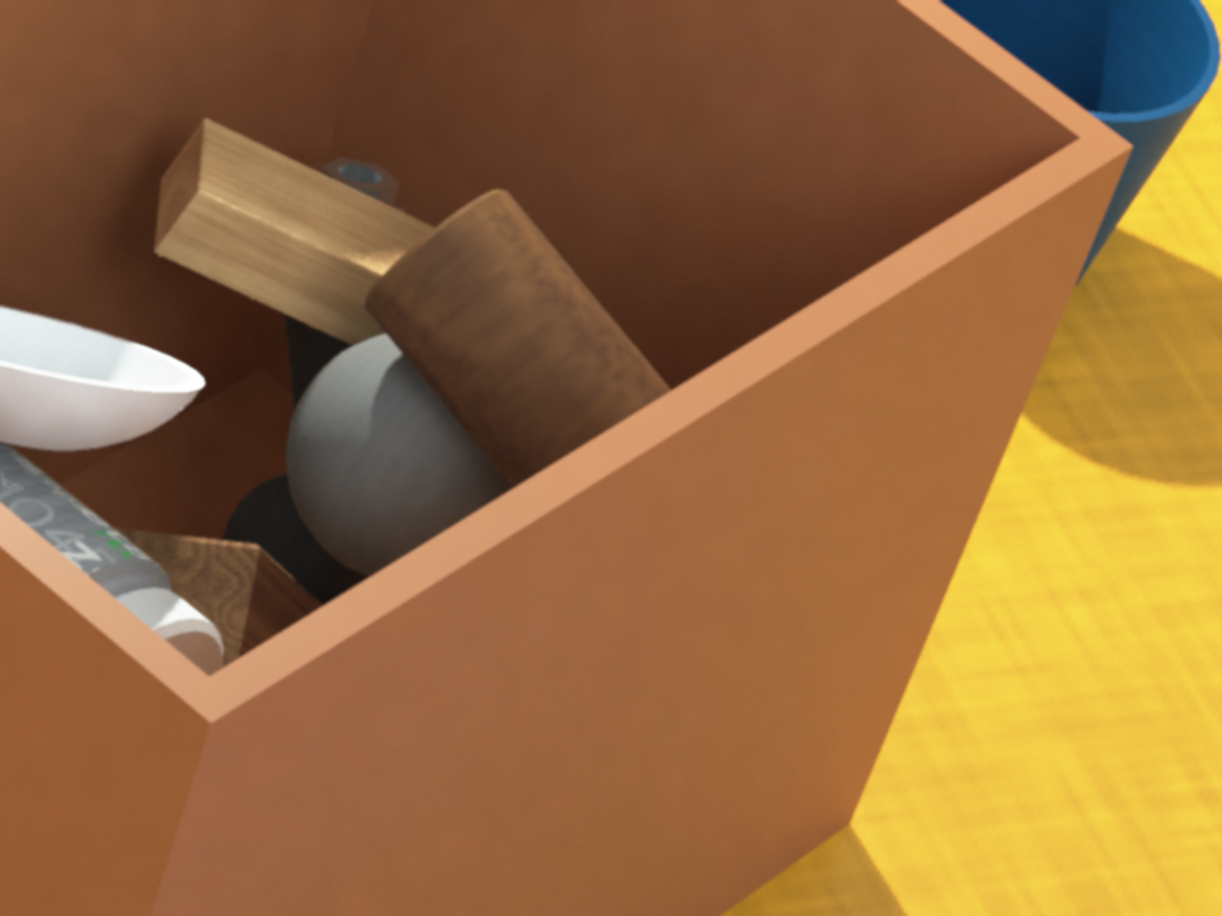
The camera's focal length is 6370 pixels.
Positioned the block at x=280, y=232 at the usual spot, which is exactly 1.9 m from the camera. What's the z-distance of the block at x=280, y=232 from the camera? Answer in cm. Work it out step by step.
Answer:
Depth ≈ 190.0 cm (given)
Answer: 190.0 cm
